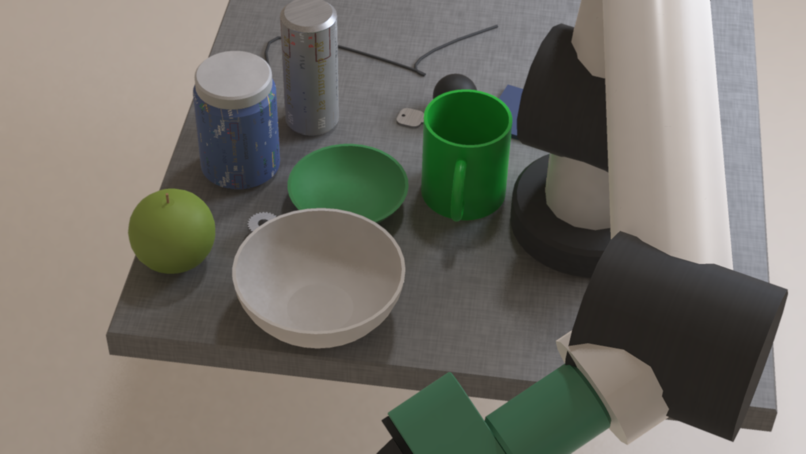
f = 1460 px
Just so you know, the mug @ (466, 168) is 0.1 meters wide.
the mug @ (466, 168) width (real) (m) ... 0.1
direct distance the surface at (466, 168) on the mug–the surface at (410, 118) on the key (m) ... 0.22
